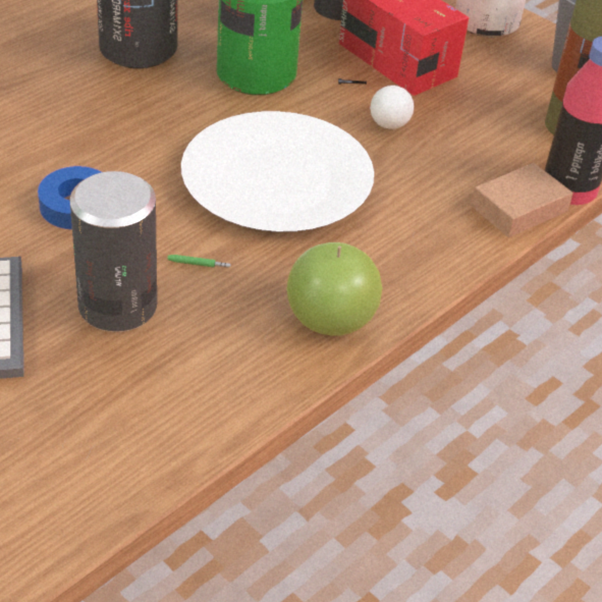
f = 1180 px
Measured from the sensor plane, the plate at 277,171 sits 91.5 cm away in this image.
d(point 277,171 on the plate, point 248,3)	13.7 cm
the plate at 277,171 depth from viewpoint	91.5 cm
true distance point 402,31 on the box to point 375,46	4.2 cm
